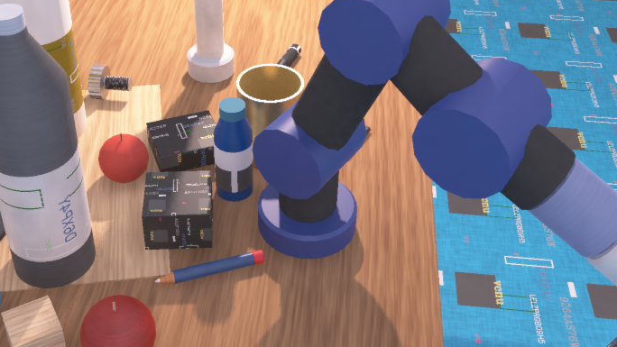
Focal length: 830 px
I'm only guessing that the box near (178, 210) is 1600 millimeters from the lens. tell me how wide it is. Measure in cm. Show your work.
Depth ~ 90.0 cm
Edge pixels: (142, 211), (212, 209)
Size in the image = sqrt((212 - 142)**2 + (211 - 209)**2) = 70 px
Actual size = depth * size in the image / focal length = 90.0 * 70 / 830 = 7.6 cm
